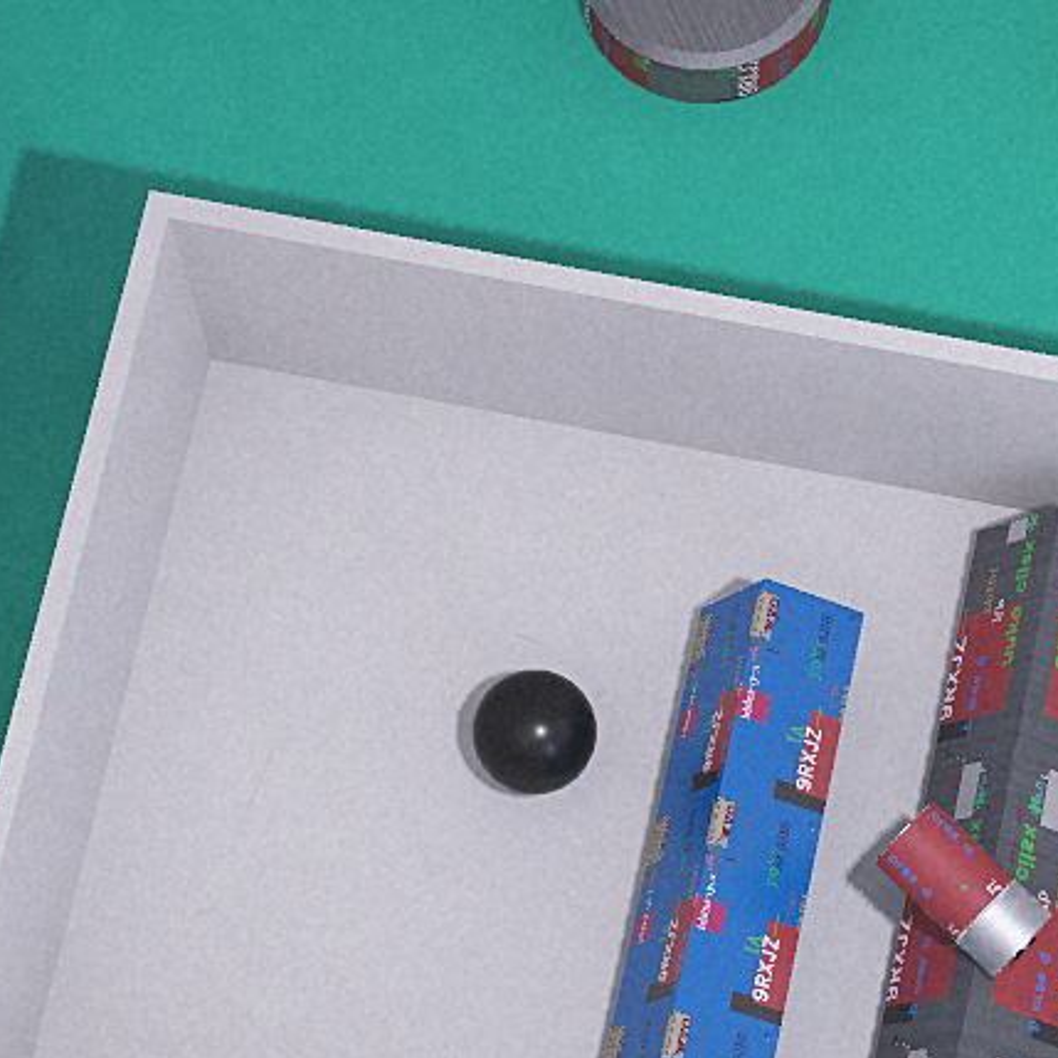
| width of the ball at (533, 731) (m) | 0.04 |
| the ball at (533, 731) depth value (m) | 1.46 |
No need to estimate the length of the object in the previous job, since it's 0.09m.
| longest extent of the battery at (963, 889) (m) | 0.05 |
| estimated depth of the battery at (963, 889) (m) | 1.4 |
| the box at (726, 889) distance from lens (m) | 1.43 |
